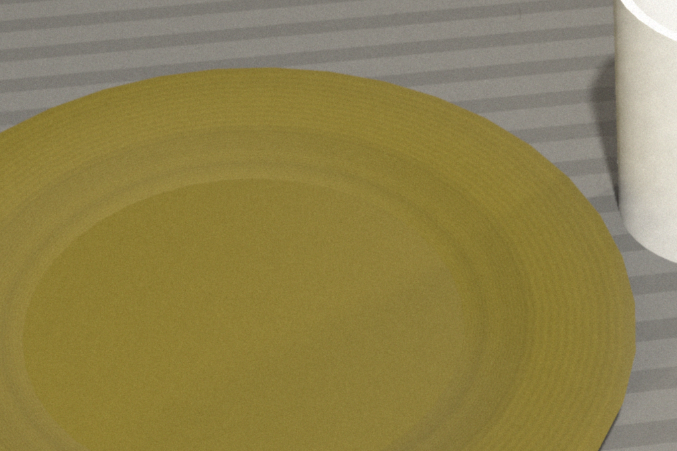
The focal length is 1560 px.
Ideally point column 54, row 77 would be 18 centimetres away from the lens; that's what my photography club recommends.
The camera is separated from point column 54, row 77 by 54.8 centimetres.
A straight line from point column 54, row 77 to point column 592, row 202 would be 19.3 centimetres long.
